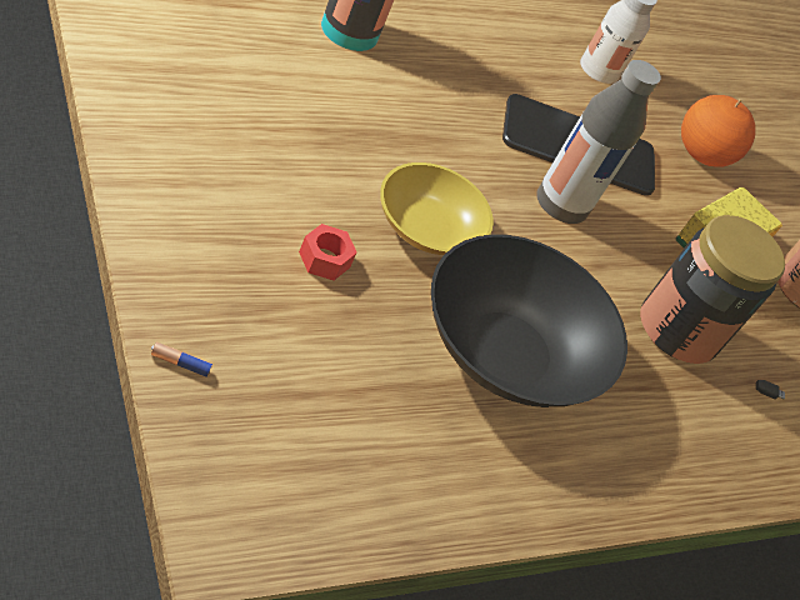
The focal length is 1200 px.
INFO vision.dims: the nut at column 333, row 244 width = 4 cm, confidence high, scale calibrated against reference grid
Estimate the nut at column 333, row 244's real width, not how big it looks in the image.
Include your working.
Physical size = 4.0 cm (given)
No estimate is needed, so the answer is 4.0 cm.
